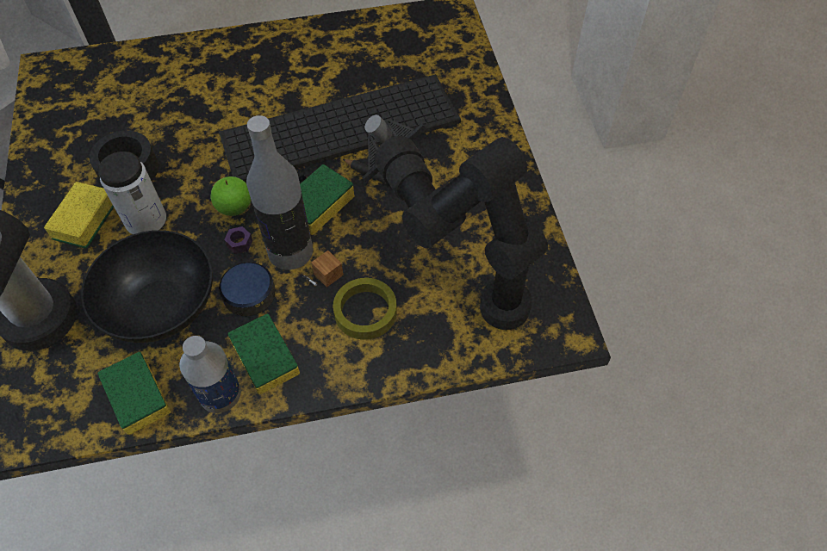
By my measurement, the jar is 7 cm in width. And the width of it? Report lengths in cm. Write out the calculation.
Real size ≈ 7.0 cm (given)
No estimate is needed, so the answer is 7.0 cm.
